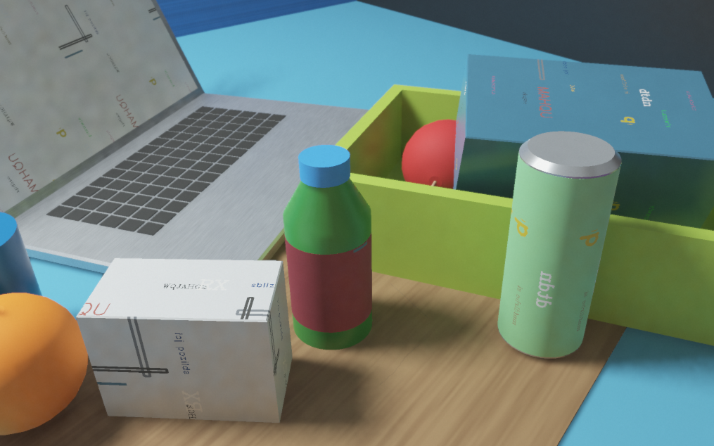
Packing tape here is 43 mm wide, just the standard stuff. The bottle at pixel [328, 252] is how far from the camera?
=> 368 mm
